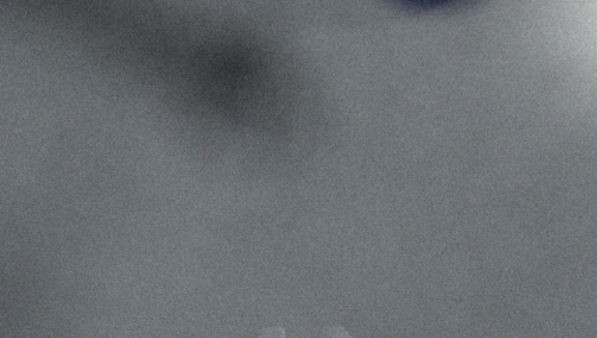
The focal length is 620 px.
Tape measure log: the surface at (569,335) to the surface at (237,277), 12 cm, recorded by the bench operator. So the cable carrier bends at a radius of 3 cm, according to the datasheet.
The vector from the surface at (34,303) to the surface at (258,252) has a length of 8 cm.
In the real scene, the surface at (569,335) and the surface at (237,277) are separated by 12 cm, point to point.
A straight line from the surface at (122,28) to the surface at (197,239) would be 7 cm long.
